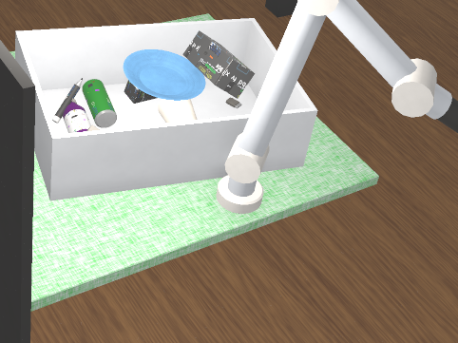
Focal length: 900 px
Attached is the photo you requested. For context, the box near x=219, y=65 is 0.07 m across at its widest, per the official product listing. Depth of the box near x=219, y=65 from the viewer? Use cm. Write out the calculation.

Actual span = 7.0 cm, as given
Edges: (207, 77), (228, 52)
Span in pixels = sqrt((228 - 207)**2 + (77 - 52)**2) = 33 px
Depth = focal length * actual span / span in pixels = 900 * 7.0 / 33 = 190.9 cm
